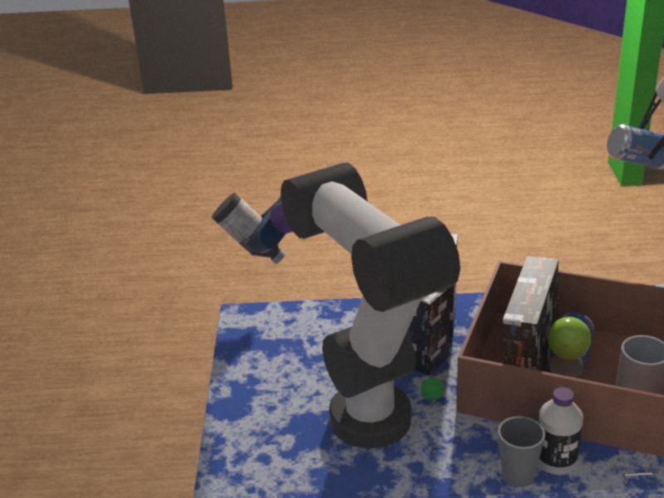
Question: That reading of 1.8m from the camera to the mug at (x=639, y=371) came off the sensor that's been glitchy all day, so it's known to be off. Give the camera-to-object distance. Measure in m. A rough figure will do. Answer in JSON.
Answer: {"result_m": 1.6}

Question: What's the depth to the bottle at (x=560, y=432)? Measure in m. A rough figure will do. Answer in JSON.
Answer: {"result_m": 1.5}

